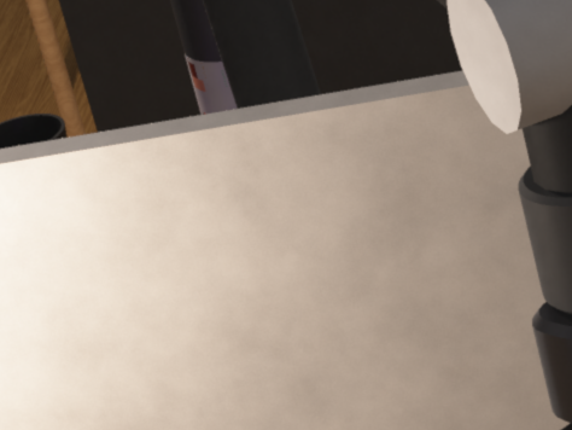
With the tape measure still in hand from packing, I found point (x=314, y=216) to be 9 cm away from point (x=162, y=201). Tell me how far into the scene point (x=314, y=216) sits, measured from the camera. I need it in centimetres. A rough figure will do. about 147 cm
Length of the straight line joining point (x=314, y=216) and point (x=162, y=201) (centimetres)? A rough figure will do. 9 cm
